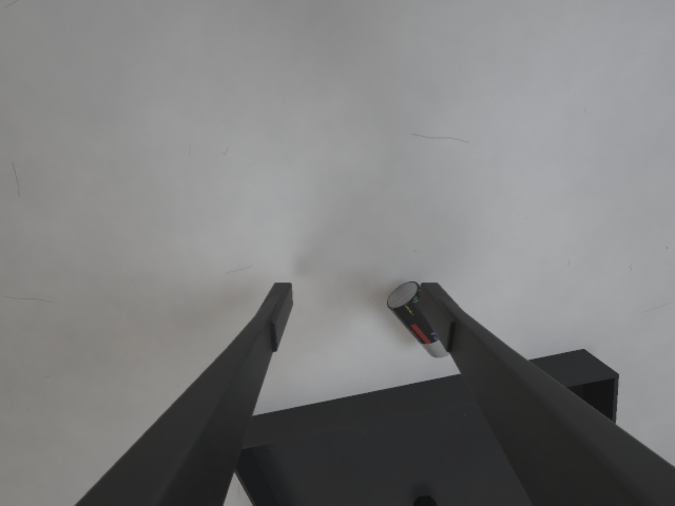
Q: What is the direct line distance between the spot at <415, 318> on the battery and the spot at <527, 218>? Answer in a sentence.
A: In the real scene, the spot at <415, 318> on the battery and the spot at <527, 218> are separated by 101 mm, point to point.
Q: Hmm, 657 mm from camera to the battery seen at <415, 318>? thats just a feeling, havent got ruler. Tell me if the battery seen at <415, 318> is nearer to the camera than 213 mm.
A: Yes.
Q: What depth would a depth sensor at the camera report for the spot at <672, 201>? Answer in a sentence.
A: The distance from the camera to the spot at <672, 201> is 168 mm.
